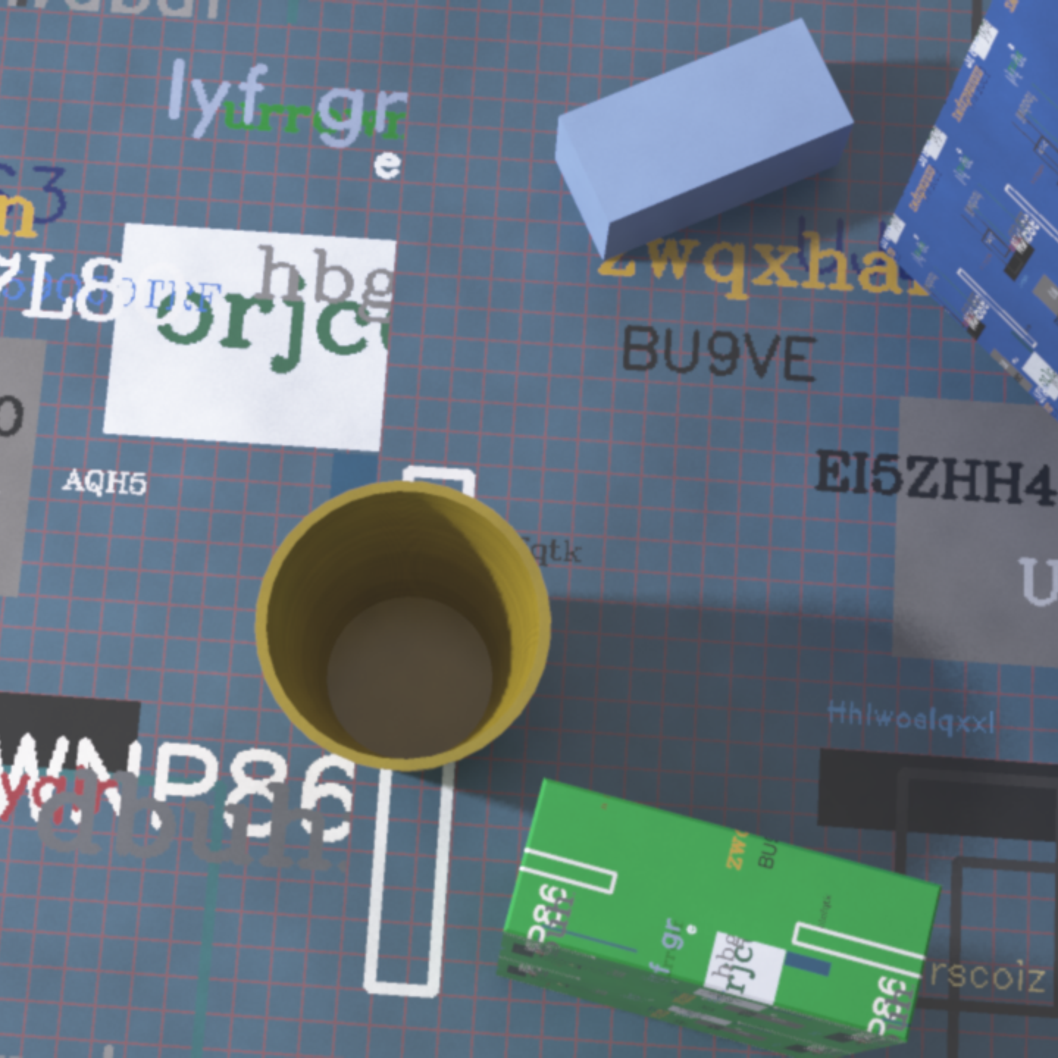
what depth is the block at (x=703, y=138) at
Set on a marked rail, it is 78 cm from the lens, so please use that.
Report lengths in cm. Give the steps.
Depth ~ 78.0 cm (your figure)
So the depth is 78.0 cm.
